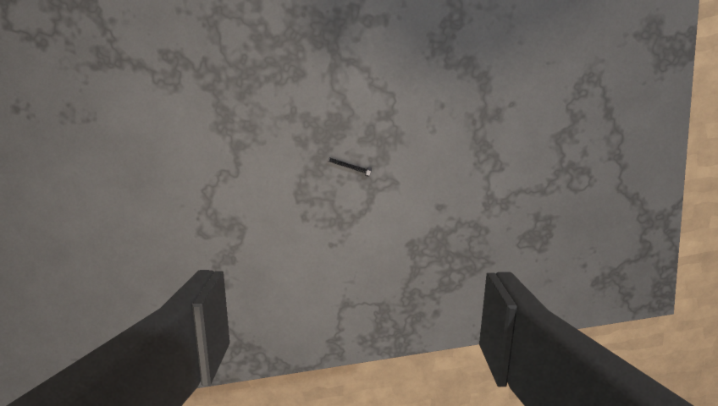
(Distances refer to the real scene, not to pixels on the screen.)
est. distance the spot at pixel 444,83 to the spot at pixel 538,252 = 0.16 m.
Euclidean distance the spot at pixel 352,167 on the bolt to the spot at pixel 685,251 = 1.32 m.
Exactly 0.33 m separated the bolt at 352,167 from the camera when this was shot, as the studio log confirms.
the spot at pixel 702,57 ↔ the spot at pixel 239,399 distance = 1.57 m.
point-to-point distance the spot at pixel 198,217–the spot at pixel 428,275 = 0.19 m.
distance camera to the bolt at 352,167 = 0.33 m.
